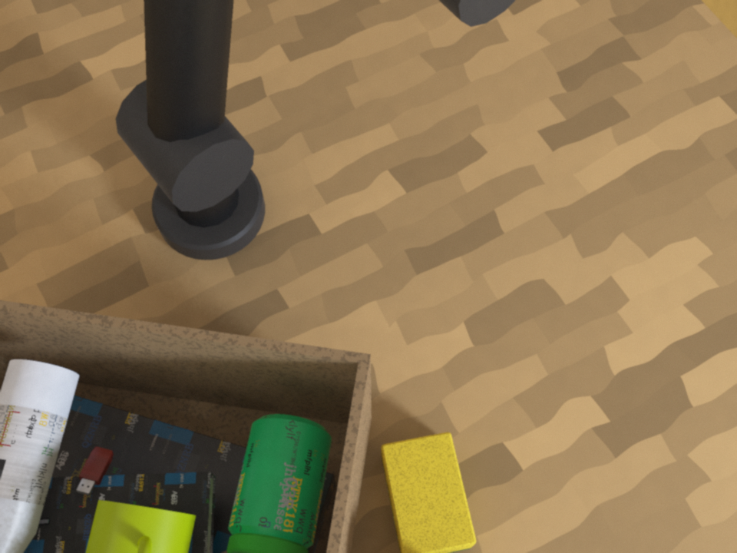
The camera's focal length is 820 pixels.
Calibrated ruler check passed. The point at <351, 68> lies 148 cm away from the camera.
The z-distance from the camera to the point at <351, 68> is 148 cm.
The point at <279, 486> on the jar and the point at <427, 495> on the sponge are 27 cm apart.
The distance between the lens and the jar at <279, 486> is 92 cm.
